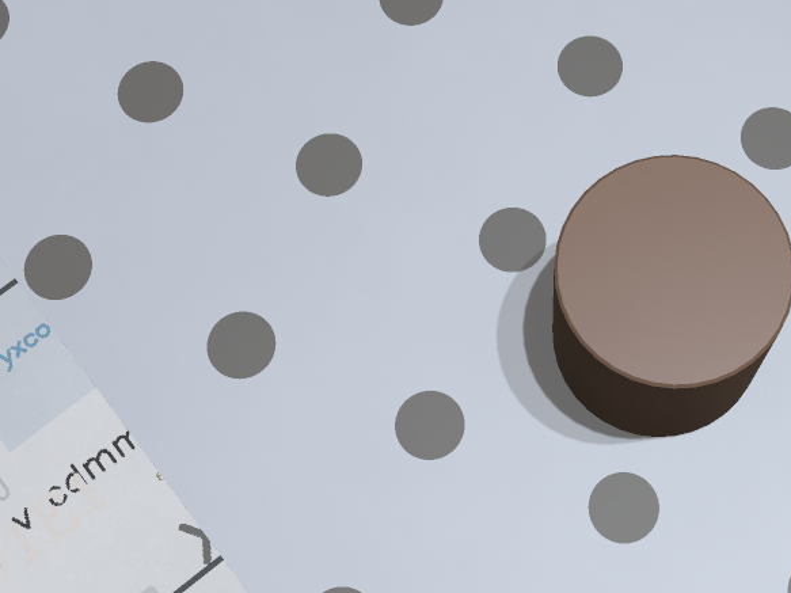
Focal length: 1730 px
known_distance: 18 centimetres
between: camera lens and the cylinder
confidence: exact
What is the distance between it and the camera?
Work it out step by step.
Distance from the camera = 18.0 cm (from the question)
There's nothing to calculate: the depth is 18.0 cm.
